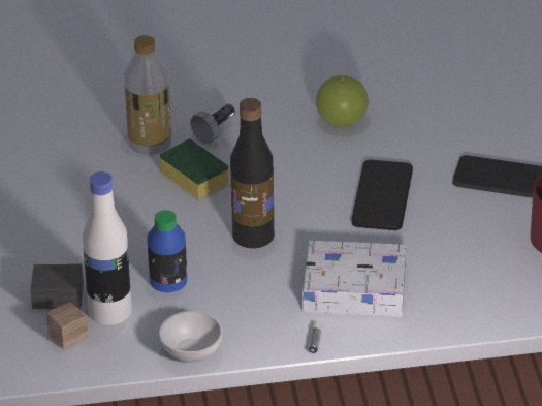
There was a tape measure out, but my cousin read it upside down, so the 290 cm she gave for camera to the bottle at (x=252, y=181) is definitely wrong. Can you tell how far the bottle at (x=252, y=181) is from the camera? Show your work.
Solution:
True span ≈ 5.9 cm
Edge pixels: (230, 173), (272, 172)
Span in pixels = √((272 - 230)² + (173 - 172)²) = 42 px
Focal length ≈ 2520 px
Depth = focal length · true span / span in pixels = 2520 · 5.9 / 42 = 354.0 cm
